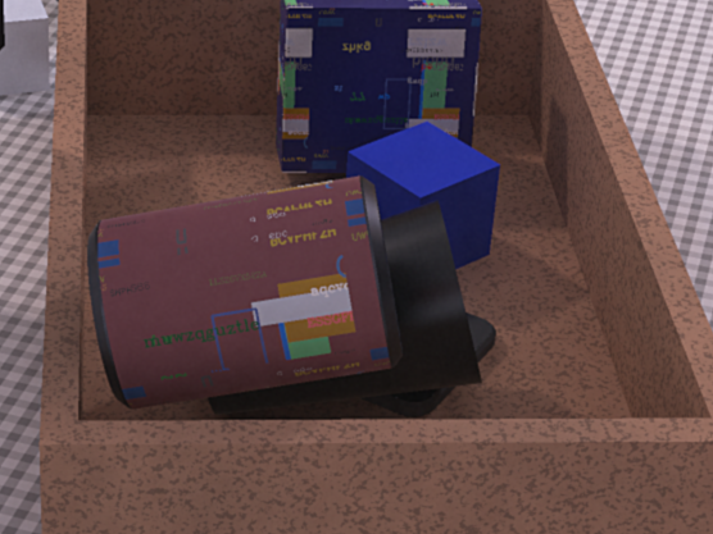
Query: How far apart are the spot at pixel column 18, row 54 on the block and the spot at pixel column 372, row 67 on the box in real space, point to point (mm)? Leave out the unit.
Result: 202
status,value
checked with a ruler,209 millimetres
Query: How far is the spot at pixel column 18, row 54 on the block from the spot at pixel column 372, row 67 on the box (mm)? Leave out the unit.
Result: 209
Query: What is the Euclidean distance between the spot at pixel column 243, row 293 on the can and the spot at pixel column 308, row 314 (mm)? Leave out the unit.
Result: 26
